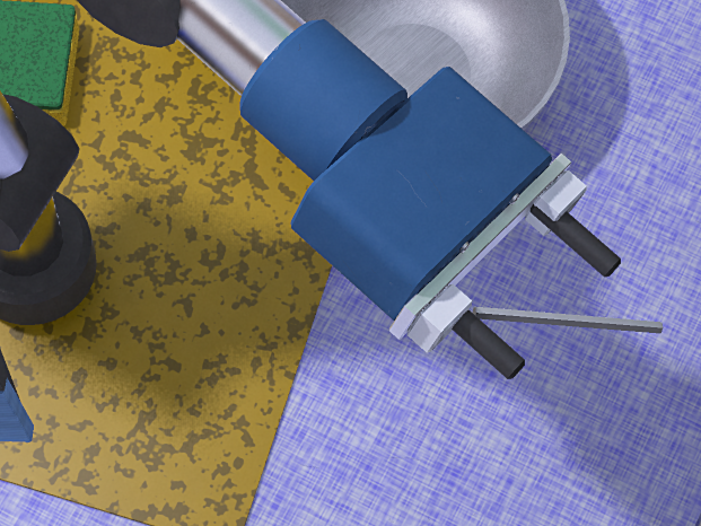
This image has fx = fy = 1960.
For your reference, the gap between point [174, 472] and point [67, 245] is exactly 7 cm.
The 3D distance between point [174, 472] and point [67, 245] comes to 7 cm.
